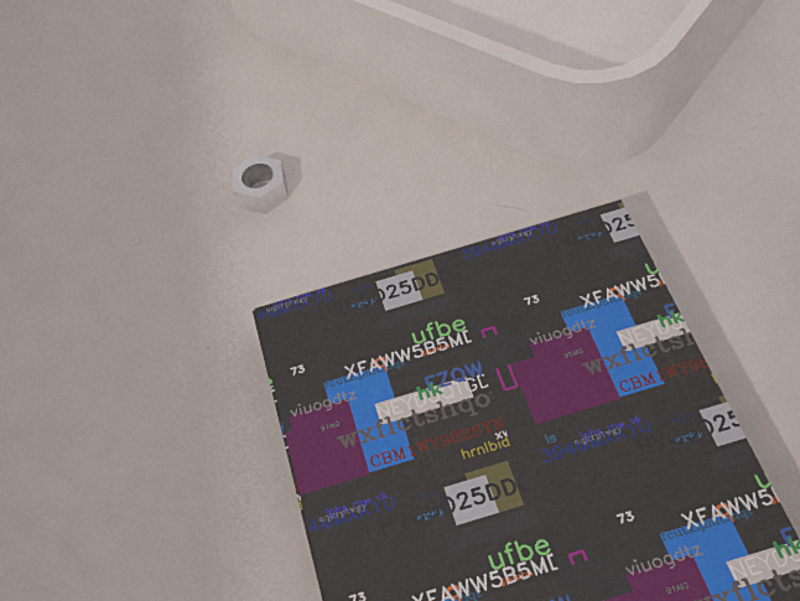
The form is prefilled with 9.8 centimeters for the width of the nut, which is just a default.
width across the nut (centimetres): 1.9
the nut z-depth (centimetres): 41.4
